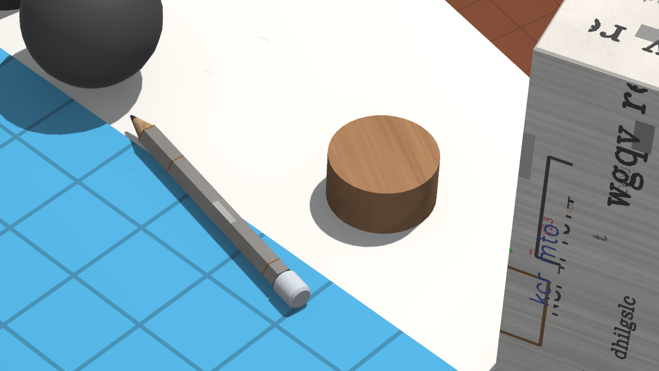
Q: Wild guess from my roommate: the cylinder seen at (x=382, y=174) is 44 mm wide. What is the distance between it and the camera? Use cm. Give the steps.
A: Real size: about 4.2 cm
Edge pixels: (327, 171), (438, 177)
Apparent size = sqrt((438 - 327)^2 + (177 - 171)^2) = 111 px
Focal length: about 2690 px
Distance from the camera = focal length * real size / apparent size = 2690 * 4.2 / 111 = 101.8 cm
